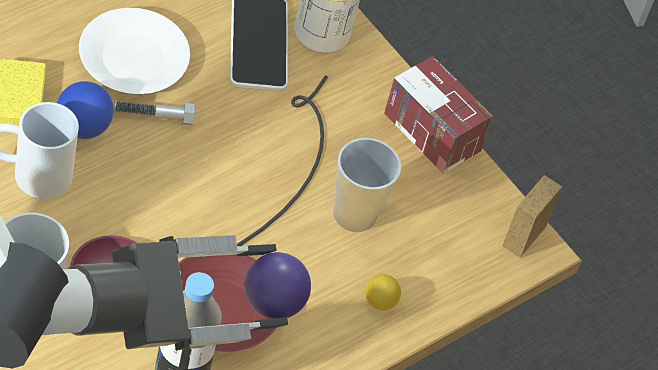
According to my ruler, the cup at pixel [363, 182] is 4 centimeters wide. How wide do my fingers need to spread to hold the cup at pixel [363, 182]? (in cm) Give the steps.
True size = 4.0 cm (given)
So the width is 4.0 cm.
